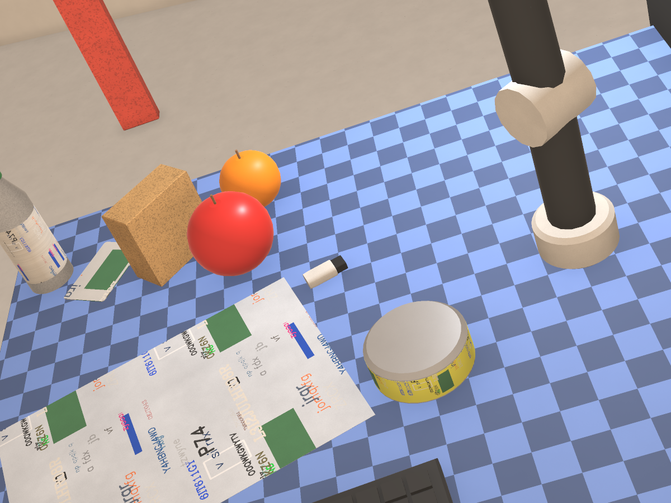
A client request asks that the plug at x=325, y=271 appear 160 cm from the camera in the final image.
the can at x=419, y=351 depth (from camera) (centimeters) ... 80
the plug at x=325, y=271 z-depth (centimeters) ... 95
